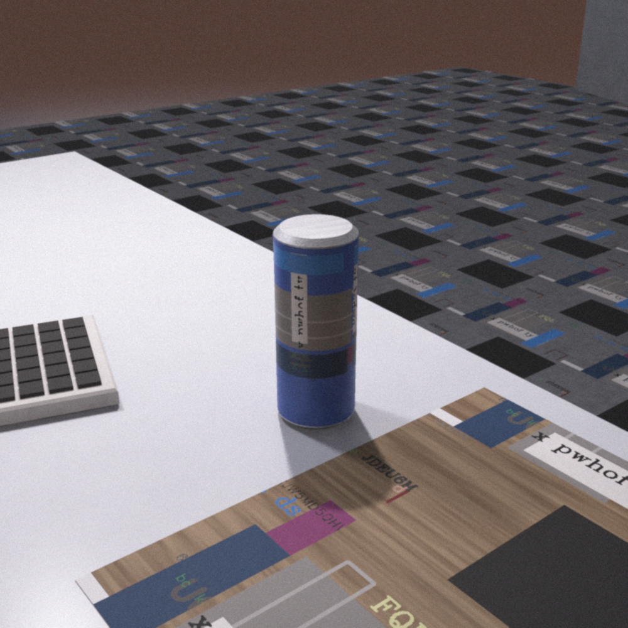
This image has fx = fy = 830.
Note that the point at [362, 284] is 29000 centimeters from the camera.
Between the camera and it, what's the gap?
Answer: I think there's been a mix-up: it looks like 251 centimeters, not 29000 centimeters.
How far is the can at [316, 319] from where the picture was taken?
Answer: 51 centimeters
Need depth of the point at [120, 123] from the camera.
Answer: 452 centimeters
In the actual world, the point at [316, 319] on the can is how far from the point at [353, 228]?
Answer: 6 centimeters
